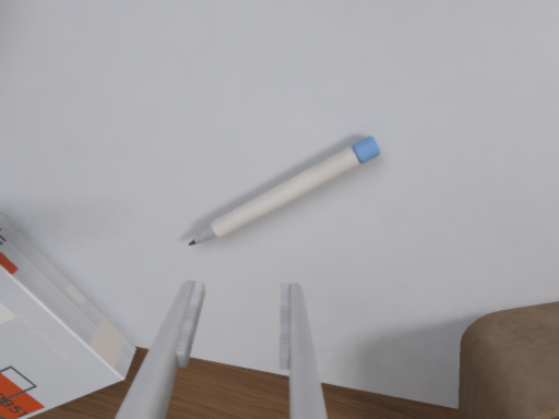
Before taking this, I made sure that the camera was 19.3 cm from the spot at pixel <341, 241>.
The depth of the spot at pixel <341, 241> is 19.3 cm.
